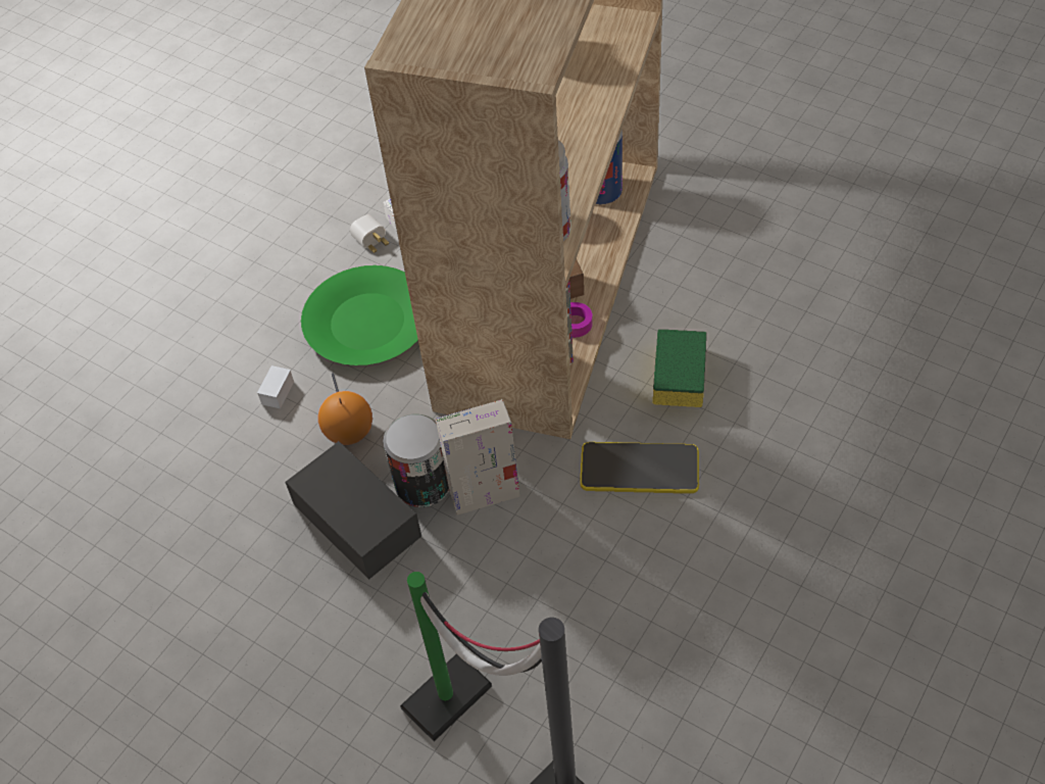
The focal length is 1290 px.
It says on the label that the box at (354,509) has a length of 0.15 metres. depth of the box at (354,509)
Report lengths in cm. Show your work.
Physical span ≈ 15.0 cm (your figure)
Edges: (309, 463), (400, 553)
Apparent span = √((400 − 309)² + (553 − 463)²) = 128 px
Depth = focal length × physical span ÷ apparent span = 1290 × 15.0 ÷ 128 = 151.2 cm
